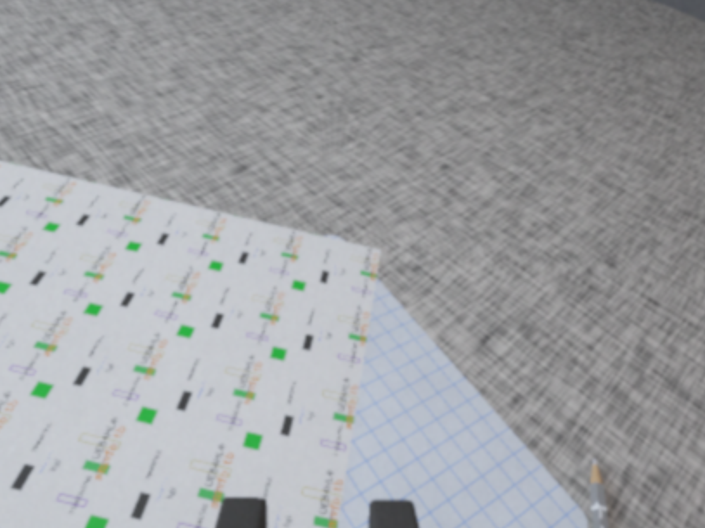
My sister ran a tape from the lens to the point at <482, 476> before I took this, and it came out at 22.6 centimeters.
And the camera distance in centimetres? 22.6 centimeters.
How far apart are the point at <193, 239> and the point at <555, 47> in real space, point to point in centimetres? Approx. 45.4 centimeters.
